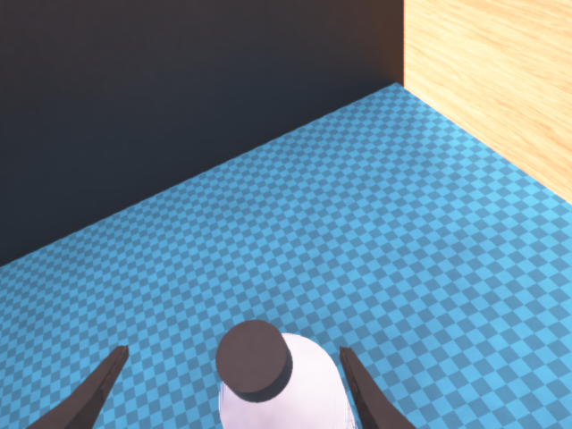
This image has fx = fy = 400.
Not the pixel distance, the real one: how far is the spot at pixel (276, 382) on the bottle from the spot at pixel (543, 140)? 1420 millimeters
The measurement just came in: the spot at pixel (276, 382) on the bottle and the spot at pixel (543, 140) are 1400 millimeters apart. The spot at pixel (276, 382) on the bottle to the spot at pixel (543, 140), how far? 1400 millimeters
